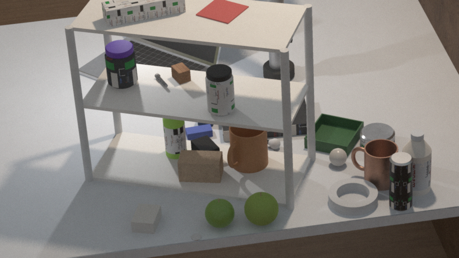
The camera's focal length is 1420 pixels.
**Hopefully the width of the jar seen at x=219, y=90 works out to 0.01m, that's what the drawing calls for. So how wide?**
0.06m

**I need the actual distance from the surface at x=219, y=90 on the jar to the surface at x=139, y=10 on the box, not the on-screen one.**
0.25m

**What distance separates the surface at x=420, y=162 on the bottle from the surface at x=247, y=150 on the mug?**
0.41m

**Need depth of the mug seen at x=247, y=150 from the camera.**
3.34m

